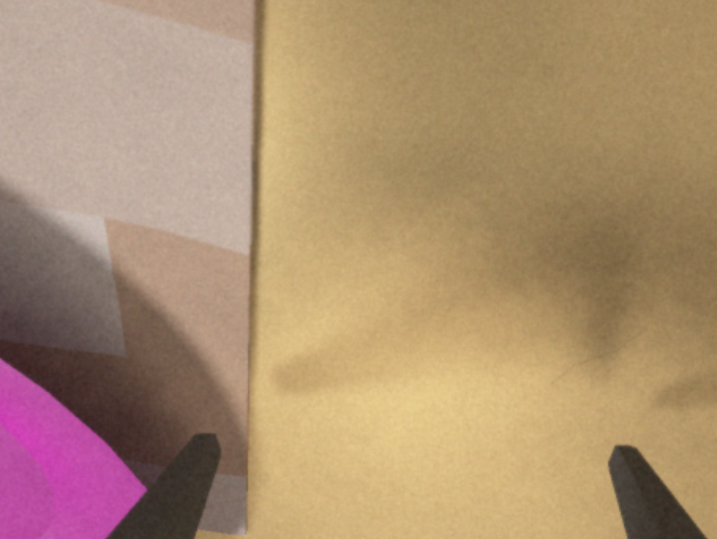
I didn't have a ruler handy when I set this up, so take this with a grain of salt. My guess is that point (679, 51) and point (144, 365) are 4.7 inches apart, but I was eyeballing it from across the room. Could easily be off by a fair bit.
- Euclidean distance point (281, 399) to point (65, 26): 3.1 inches.
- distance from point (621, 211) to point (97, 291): 4 inches.
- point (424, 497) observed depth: 5.2 inches.
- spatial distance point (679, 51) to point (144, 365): 4.6 inches.
